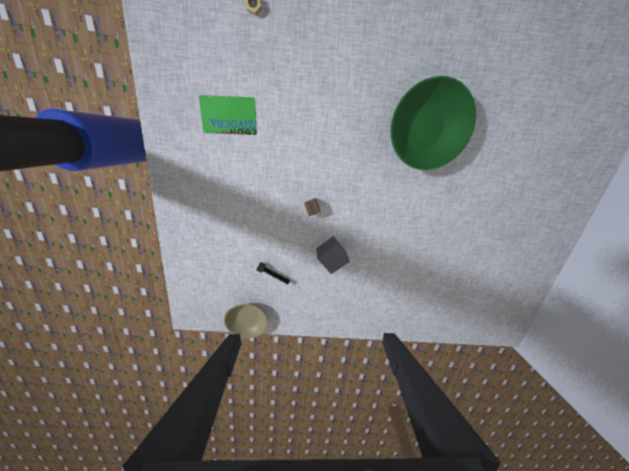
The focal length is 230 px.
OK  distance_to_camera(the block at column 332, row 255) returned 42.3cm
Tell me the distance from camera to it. 42.3cm
